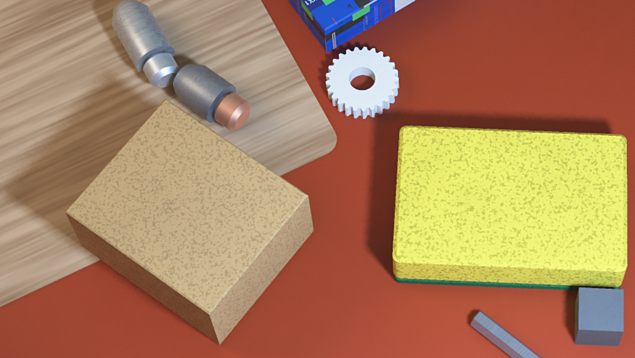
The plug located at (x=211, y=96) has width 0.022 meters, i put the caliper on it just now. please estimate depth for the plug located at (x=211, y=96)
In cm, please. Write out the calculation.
Physical size = 2.2 cm (as stated)
Endpoints: (199, 115), (224, 79)
Apparent size = √((224 − 199)² + (115 − 79)²) = 44 px
Focal length ≈ 1640 px
Depth = focal length × physical size ÷ apparent size = 1640 × 2.2 ÷ 44 = 82.0 cm
